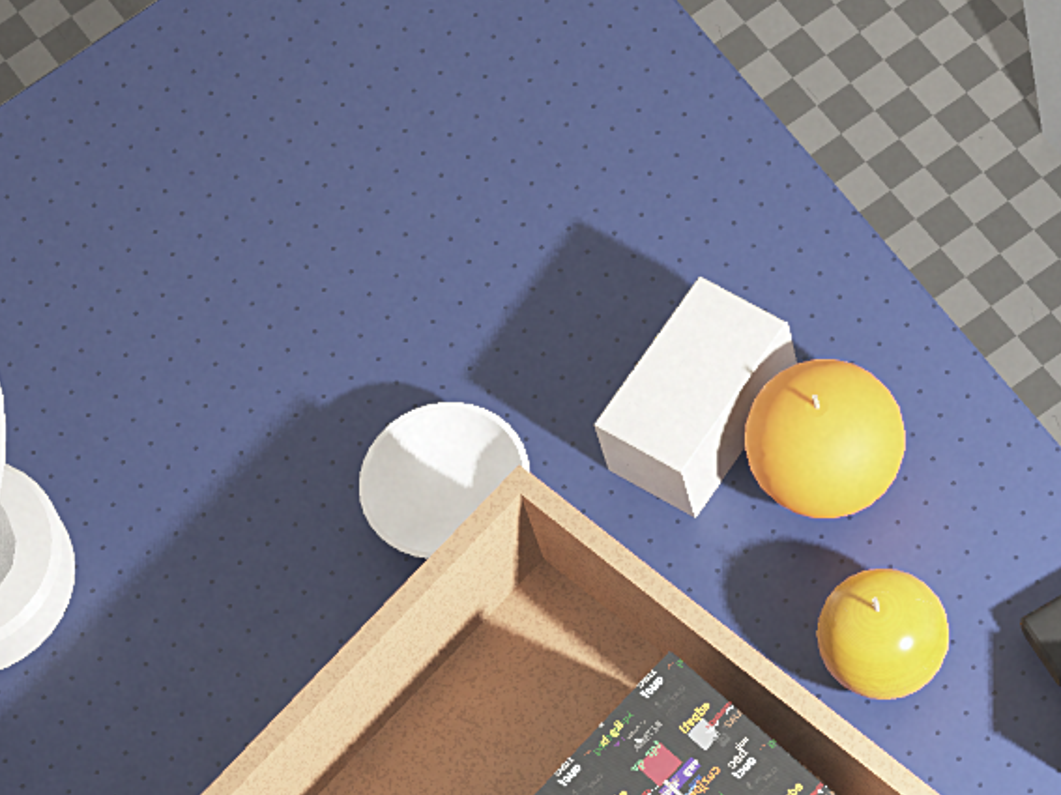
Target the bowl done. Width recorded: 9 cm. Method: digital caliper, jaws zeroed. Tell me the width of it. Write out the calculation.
Real span ≈ 9.0 cm (as stated)
There's nothing to calculate: the width is 9.0 cm.
